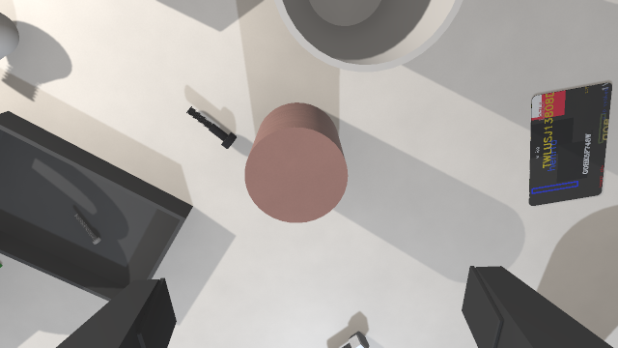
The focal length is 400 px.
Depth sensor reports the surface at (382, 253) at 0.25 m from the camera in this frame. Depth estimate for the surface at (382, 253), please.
0.25 m.

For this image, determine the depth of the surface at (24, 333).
Roughly 0.27 m.

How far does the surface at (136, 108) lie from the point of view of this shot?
Roughly 0.214 m.

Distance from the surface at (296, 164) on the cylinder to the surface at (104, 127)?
Roughly 0.115 m.

